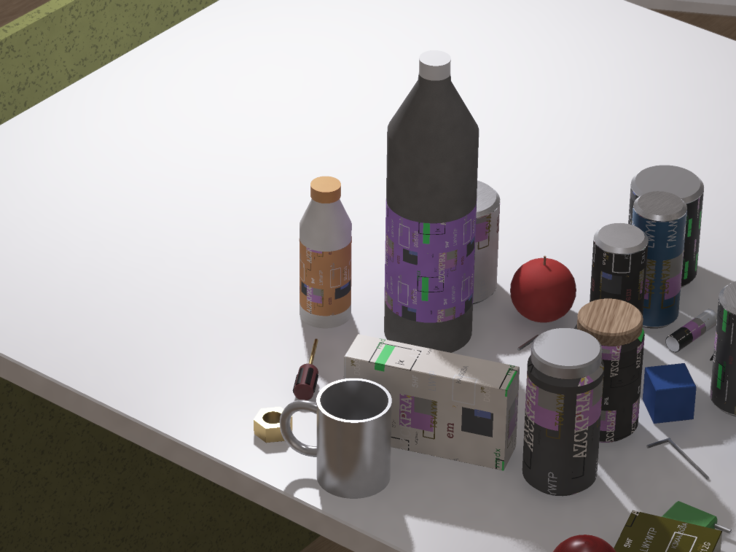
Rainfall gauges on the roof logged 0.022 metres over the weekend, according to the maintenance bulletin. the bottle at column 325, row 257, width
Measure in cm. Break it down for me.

Depth: about 295.7 cm
Opposite edges: (299, 251), (351, 251)
Apparent size = 351 - 299 = 52 px
Focal length: about 3000 px
Physical size = depth * apparent size / focal length = 295.7 * 52 / 3000 = 5.1 cm
